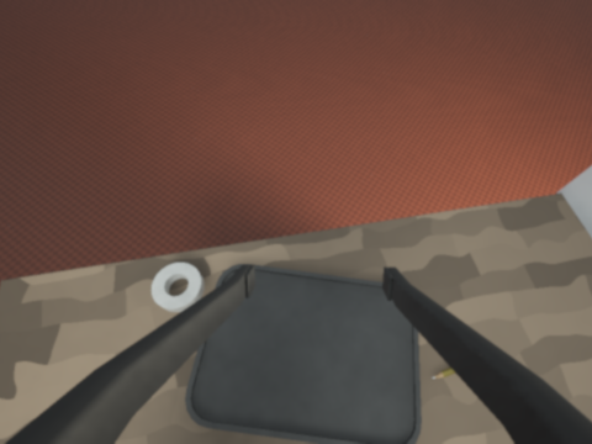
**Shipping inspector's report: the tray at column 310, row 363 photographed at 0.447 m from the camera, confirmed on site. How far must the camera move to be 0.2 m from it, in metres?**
0.247 m

